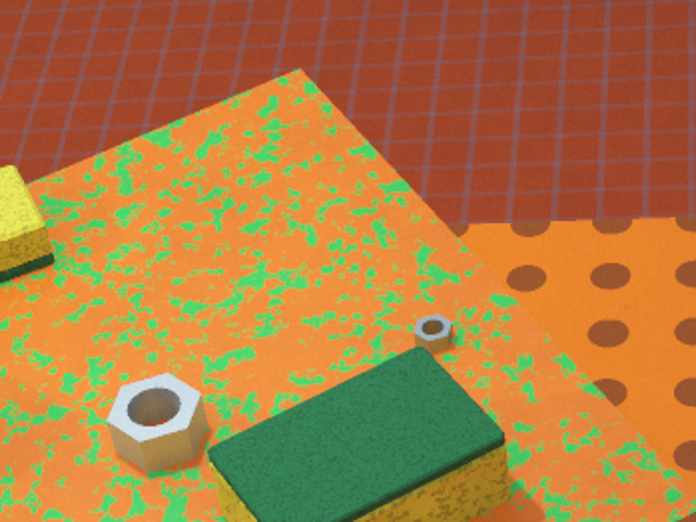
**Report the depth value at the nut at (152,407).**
~110.8 cm.

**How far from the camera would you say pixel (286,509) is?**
~100.5 cm.

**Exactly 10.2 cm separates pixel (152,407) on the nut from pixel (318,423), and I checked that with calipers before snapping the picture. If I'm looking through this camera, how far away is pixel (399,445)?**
~102.8 cm.

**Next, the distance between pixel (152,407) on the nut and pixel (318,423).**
10.2 cm.

